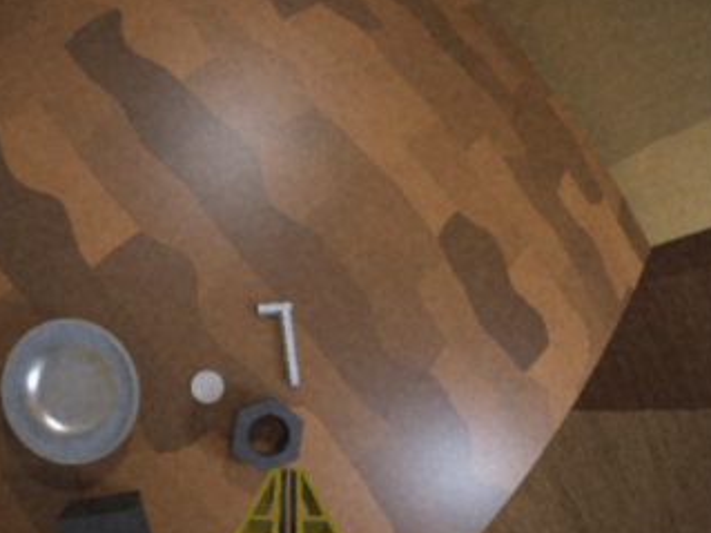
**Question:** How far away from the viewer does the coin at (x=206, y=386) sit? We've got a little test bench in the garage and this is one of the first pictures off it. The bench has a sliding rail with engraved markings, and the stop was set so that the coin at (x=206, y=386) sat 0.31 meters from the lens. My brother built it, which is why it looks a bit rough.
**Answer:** 0.31 meters

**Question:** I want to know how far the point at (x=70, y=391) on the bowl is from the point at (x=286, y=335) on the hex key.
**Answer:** 0.171 meters

